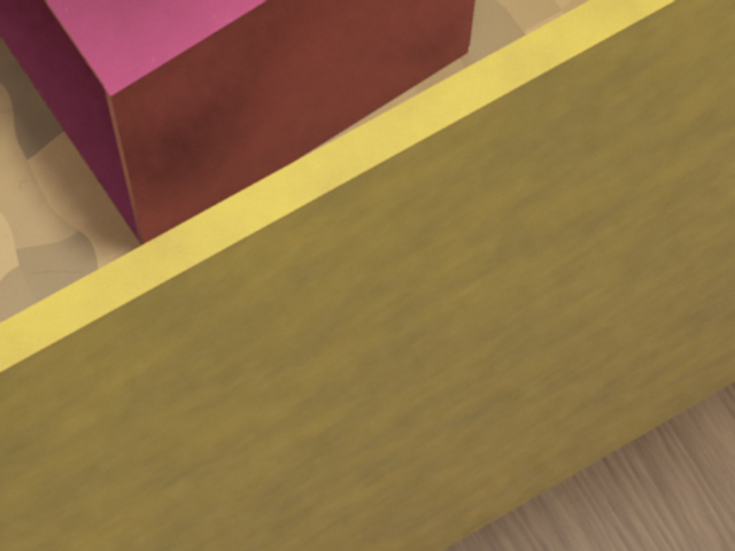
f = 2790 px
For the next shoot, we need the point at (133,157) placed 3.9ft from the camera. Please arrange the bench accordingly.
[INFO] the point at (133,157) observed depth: 5.1ft.
